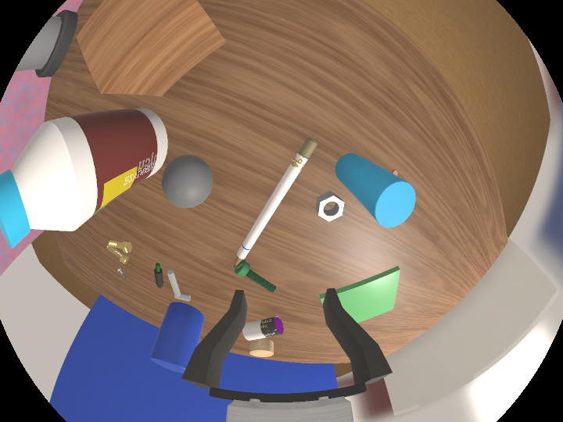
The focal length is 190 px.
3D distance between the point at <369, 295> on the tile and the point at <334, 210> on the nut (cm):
14
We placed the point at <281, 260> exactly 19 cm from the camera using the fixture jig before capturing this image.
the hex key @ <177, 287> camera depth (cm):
20.2
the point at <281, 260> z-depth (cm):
19
